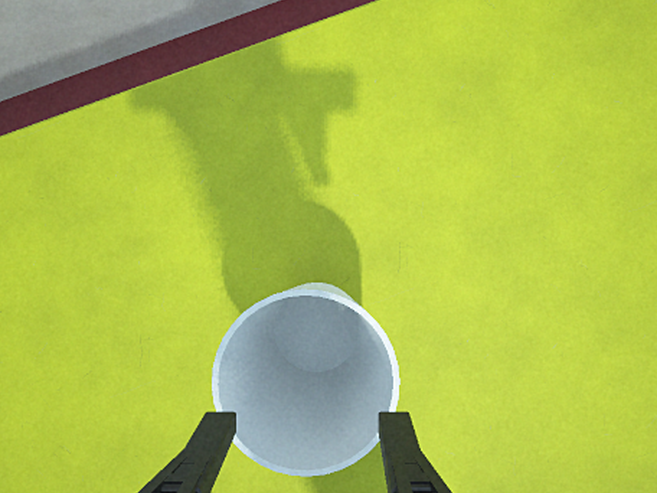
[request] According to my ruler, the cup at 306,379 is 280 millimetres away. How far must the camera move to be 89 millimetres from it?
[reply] 191 millimetres.
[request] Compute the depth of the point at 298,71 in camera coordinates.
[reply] 275 millimetres.
